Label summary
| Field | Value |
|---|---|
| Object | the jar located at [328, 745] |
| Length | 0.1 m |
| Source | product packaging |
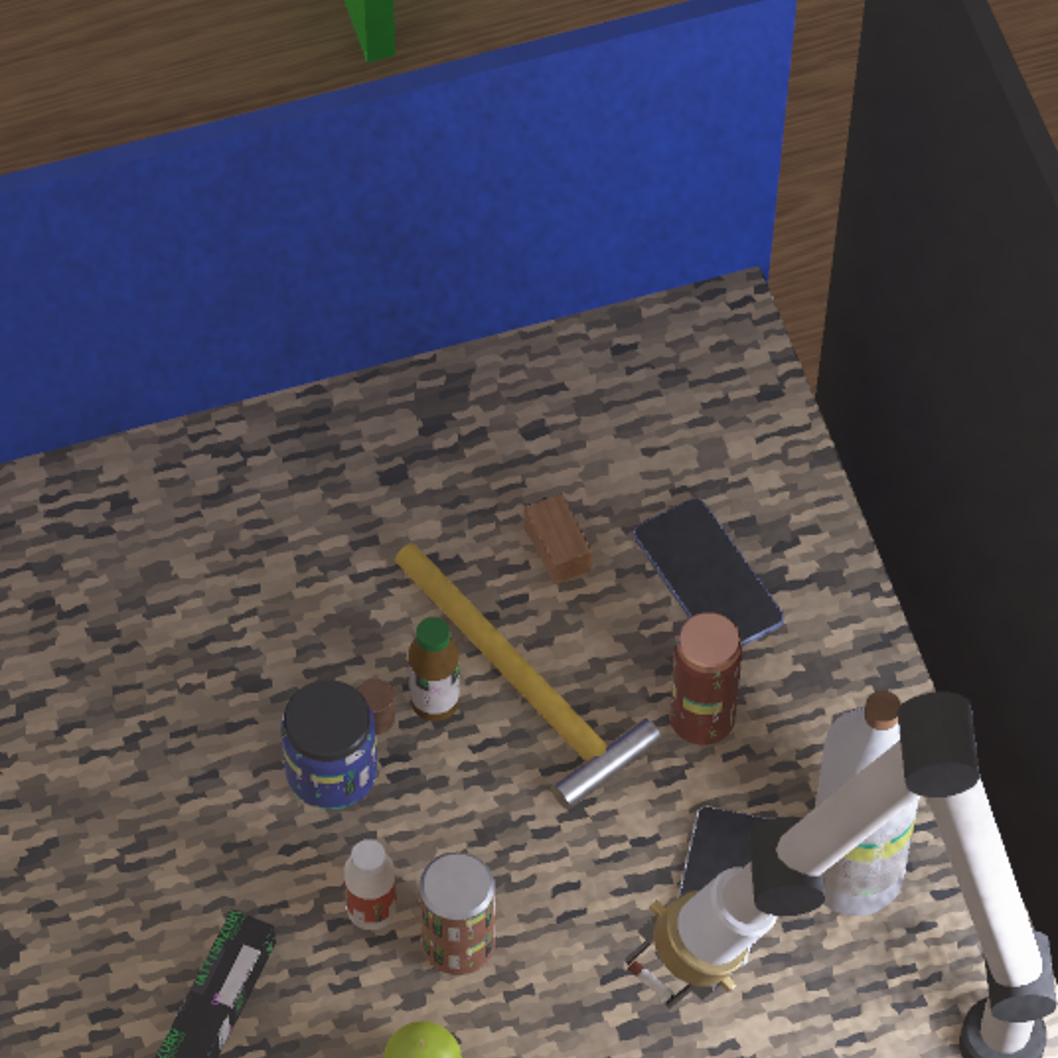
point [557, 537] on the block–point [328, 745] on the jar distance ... 0.28 m
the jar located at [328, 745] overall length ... 0.1 m
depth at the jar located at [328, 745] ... 2.97 m
